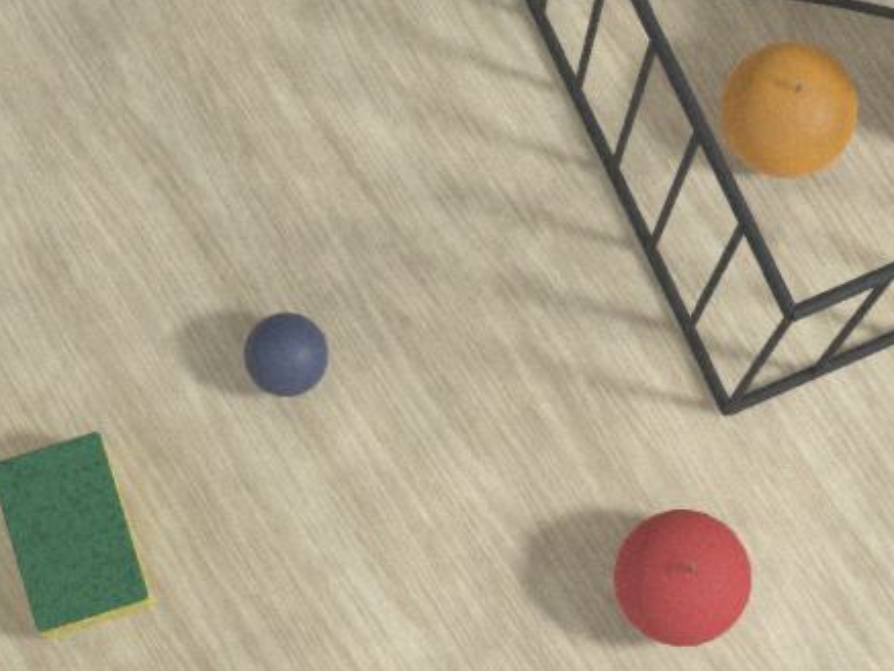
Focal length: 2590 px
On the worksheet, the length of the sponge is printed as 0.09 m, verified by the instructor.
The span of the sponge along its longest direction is 0.09 m.
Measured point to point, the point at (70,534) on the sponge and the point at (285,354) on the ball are 0.14 m apart.
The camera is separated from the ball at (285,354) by 1.28 m.
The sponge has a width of 0.06 m.
